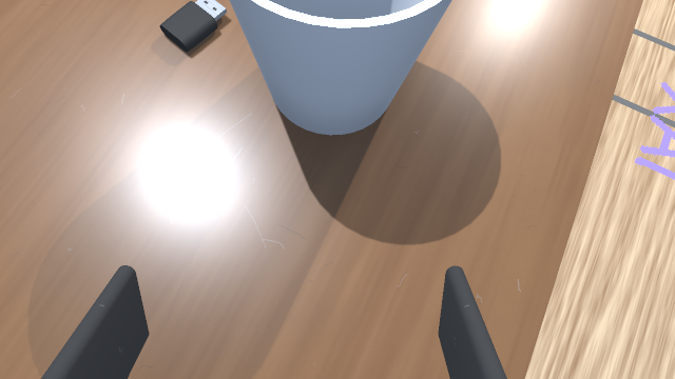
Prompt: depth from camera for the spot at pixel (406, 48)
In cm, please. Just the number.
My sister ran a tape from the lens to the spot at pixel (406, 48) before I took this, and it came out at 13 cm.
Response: 13

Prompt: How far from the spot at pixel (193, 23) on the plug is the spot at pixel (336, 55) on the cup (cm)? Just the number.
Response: 9.4

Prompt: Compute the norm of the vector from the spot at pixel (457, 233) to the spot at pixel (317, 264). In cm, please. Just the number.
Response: 5.1

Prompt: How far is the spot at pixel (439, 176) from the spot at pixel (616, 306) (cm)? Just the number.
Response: 7.5

